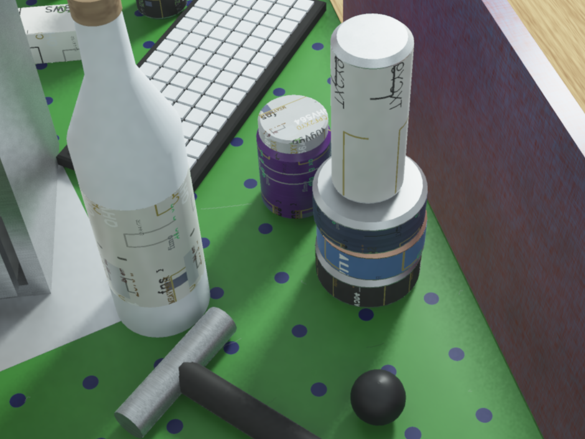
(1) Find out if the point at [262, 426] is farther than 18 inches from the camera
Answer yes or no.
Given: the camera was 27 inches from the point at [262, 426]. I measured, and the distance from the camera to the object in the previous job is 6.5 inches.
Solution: Yes
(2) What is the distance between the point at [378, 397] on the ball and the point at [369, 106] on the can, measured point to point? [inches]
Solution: 8 inches
